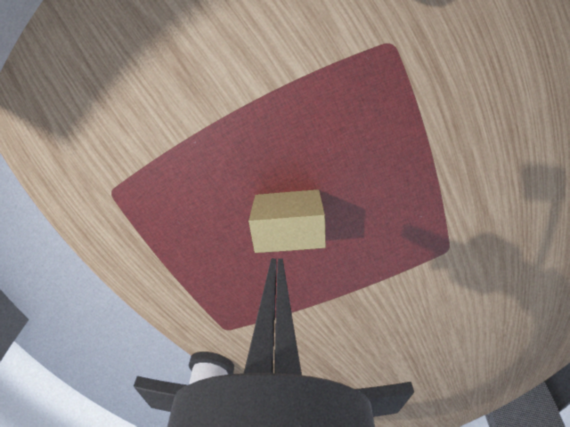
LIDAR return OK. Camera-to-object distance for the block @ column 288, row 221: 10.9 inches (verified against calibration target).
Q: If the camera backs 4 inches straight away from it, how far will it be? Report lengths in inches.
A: 14.9 inches
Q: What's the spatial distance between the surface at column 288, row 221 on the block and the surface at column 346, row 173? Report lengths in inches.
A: 3.8 inches
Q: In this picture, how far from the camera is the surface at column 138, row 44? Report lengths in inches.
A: 9.5 inches
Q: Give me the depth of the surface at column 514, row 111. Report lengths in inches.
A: 10.4 inches
